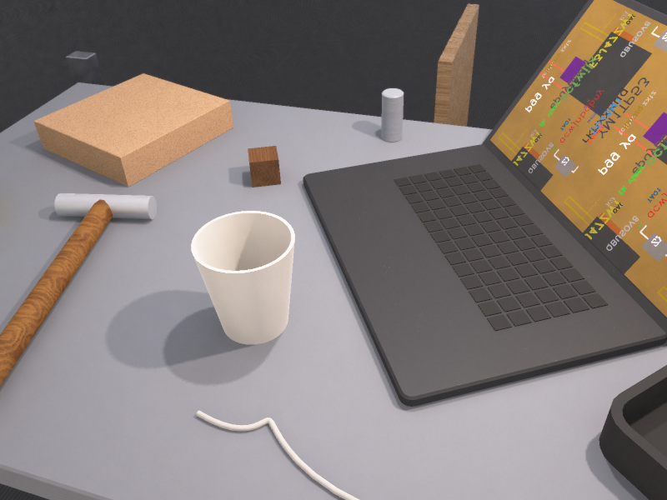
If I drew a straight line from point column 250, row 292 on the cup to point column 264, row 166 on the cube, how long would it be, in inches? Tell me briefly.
The distance is about 11 in.

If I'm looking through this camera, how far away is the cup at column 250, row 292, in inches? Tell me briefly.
I'd estimate 20.4 in.

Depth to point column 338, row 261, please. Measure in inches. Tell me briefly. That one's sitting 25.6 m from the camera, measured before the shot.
That 25.6 m doesn't fit this picture. I'd estimate 25.6 in.

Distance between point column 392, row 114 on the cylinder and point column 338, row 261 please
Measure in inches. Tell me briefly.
Roughly 10.6 in in a straight line.

